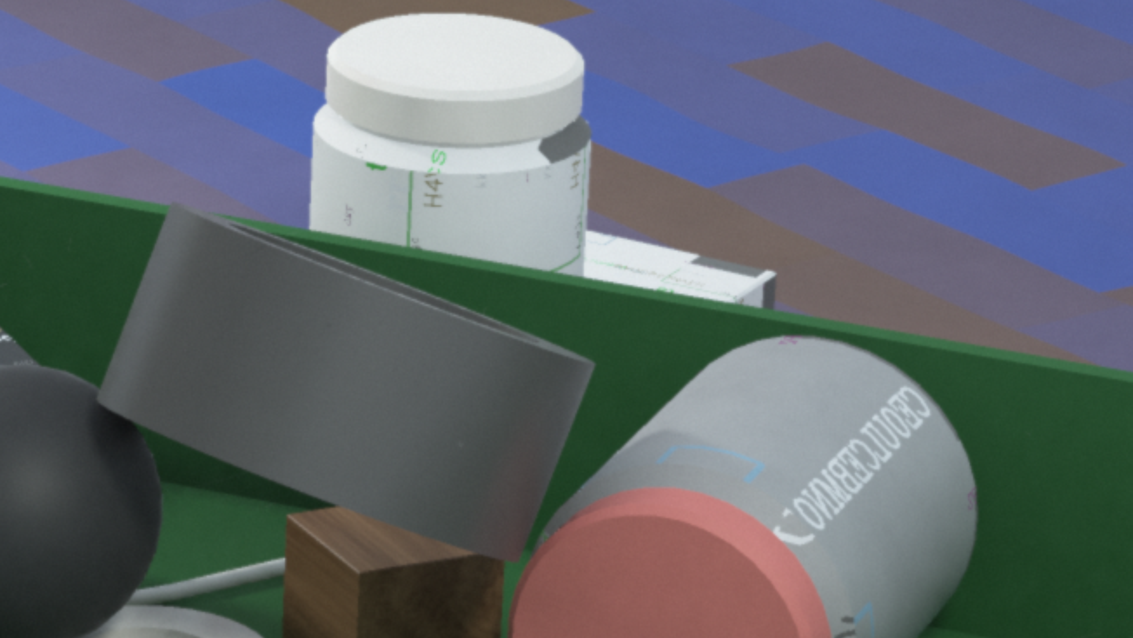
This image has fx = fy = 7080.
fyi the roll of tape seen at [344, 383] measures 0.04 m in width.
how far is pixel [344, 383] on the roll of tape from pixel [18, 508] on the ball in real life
approx. 0.07 m

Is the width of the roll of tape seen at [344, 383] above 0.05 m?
no

